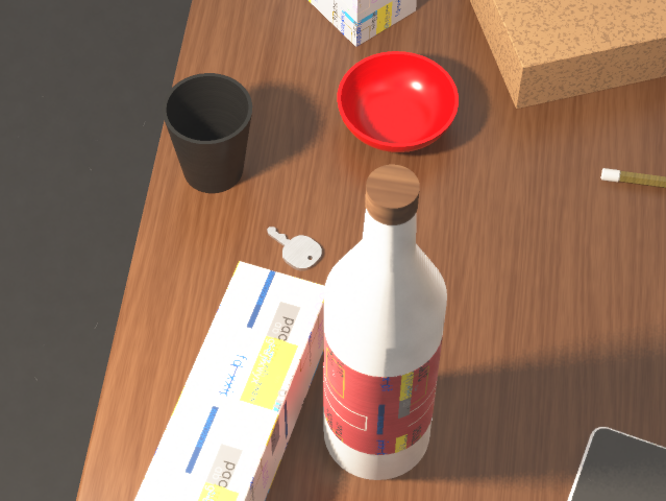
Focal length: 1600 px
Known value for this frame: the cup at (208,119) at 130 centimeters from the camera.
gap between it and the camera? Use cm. 130 centimeters
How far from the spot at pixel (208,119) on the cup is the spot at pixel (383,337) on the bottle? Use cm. 36.9 centimeters
